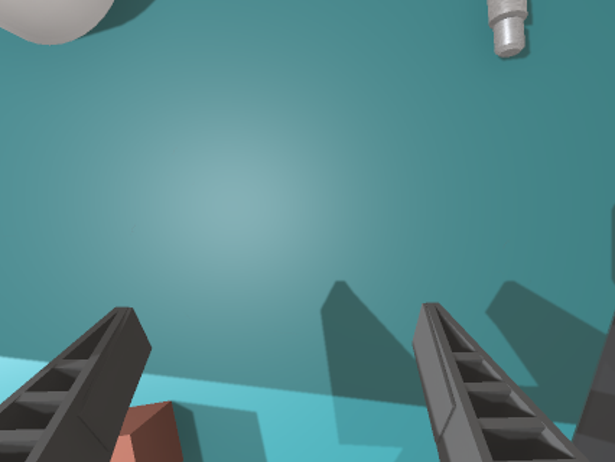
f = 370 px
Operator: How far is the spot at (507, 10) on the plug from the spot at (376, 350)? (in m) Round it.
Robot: 0.16 m
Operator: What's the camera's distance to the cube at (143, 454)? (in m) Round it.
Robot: 0.18 m
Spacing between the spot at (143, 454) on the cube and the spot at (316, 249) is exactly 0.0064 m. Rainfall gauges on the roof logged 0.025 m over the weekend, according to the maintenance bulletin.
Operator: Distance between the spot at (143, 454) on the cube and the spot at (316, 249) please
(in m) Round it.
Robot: Roughly 0.12 m. The 0.0064 m figure must have the wrong number or unit.
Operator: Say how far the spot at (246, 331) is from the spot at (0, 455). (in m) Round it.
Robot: 0.12 m
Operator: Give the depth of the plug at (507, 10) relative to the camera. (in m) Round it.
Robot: 0.15 m
